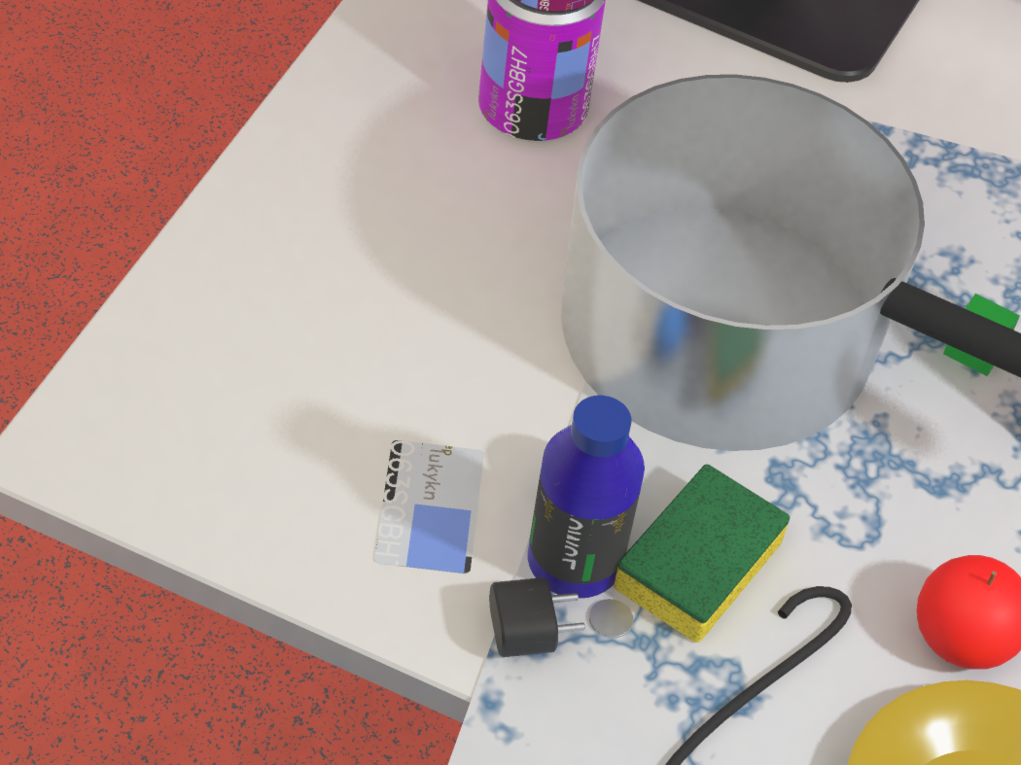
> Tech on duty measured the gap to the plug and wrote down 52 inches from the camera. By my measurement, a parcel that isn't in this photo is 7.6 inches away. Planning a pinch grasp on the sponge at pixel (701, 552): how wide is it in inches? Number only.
2.9
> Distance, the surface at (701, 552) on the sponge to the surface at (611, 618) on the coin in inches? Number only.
2.9
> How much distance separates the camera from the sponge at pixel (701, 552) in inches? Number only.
53.5
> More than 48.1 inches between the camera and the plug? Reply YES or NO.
YES
